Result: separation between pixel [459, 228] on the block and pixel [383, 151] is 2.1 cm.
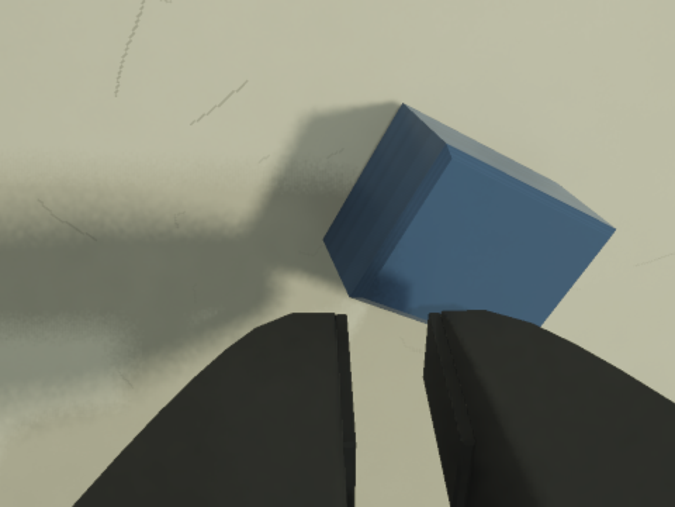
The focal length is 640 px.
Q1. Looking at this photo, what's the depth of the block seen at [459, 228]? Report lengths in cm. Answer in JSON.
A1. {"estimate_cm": 10.5}

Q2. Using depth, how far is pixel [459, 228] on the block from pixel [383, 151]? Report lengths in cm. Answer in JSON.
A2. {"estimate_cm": 2.1}

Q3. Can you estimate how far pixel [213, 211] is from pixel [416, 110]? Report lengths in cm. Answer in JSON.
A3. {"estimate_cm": 4.1}

